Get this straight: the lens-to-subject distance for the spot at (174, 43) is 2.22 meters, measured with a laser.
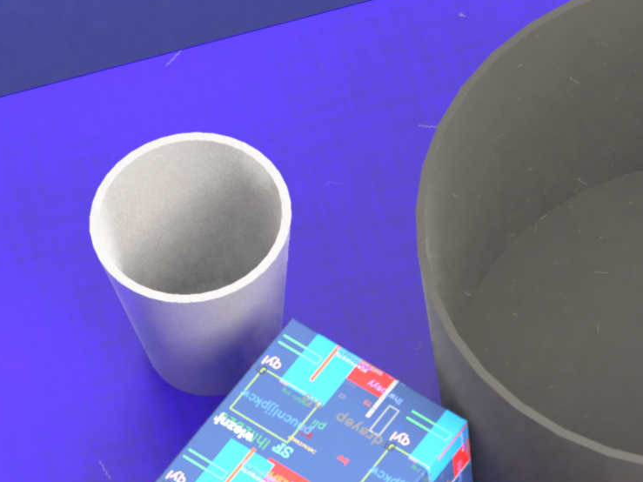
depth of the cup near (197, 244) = 1.58 meters
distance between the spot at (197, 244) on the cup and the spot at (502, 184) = 0.12 meters
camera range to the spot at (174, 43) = 2.22 meters
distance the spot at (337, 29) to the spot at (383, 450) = 0.26 meters
